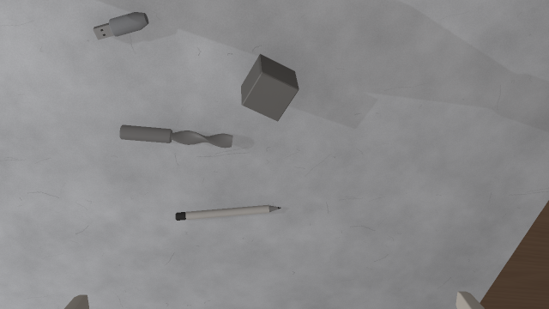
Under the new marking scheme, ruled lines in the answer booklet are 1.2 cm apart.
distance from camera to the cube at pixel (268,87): 35.3 cm
